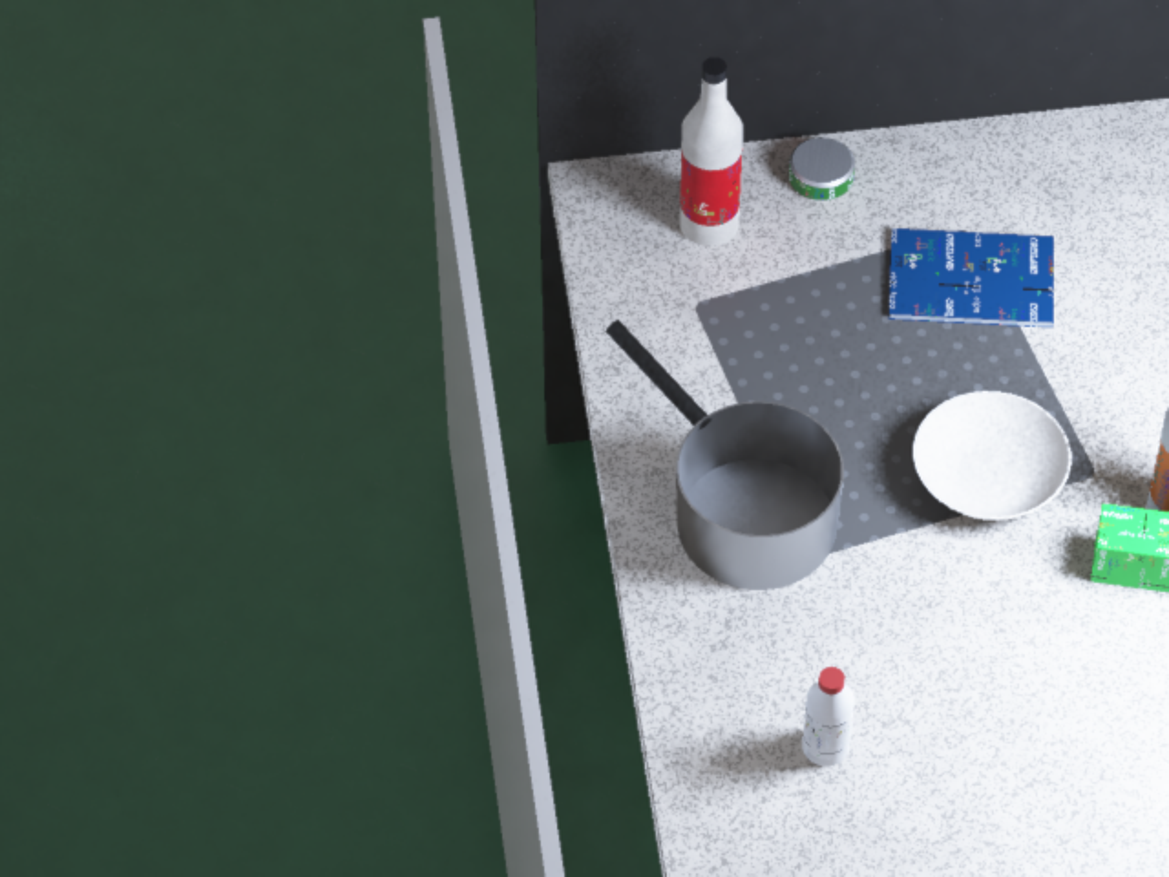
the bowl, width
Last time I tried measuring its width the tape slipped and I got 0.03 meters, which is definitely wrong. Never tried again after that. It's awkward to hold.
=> It's about 0.19 meters across.
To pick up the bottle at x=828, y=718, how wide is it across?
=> I'd say 0.05 meters.
